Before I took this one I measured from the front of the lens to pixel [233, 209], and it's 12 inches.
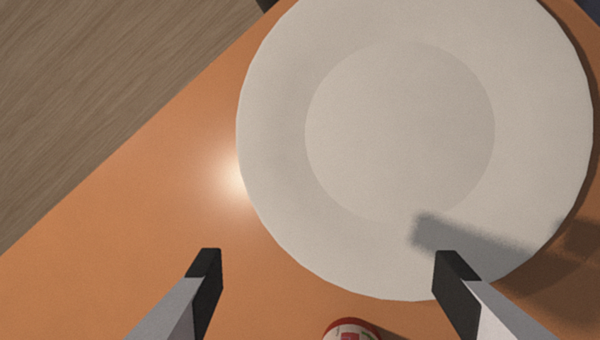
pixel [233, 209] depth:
12 inches
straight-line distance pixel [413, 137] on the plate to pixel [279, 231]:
5.2 inches
